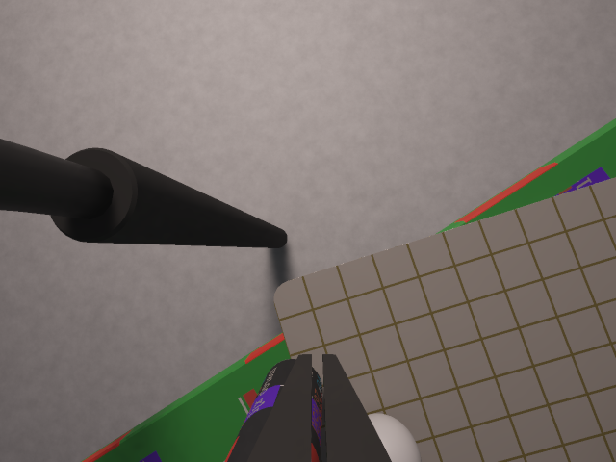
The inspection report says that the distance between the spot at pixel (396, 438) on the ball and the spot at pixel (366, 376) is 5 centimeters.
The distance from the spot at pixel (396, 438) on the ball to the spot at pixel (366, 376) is 5 centimeters.
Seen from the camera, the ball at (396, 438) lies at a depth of 20 centimeters.
